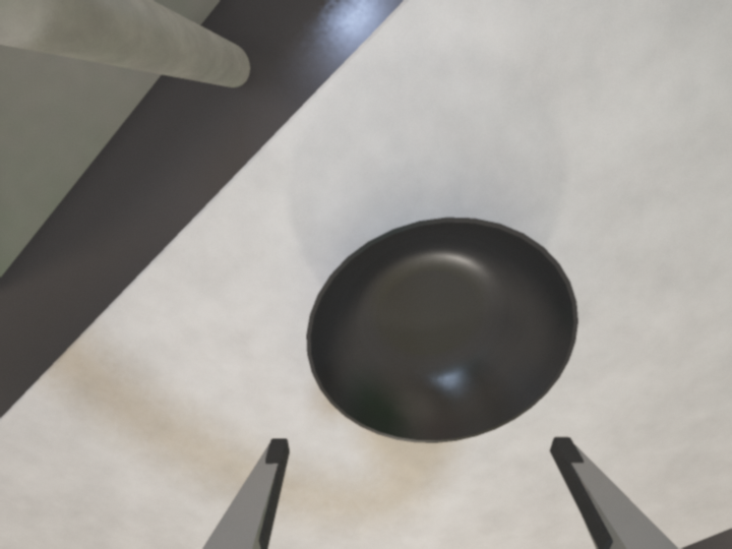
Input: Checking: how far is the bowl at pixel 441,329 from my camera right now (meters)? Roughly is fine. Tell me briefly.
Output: The camera sees the bowl at pixel 441,329 at a depth of 0.29 meters.
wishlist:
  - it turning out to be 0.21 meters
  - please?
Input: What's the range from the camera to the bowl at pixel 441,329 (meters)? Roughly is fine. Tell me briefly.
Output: The distance between the lens and the bowl at pixel 441,329 is 0.29 meters.
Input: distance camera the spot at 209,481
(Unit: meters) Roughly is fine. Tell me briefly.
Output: The camera is separated from the spot at 209,481 by 0.36 meters.
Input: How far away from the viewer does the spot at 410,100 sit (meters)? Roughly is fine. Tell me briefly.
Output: The distance between the lens and the spot at 410,100 is 0.22 meters.
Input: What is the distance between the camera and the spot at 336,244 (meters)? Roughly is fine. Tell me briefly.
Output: The camera is separated from the spot at 336,244 by 0.26 meters.
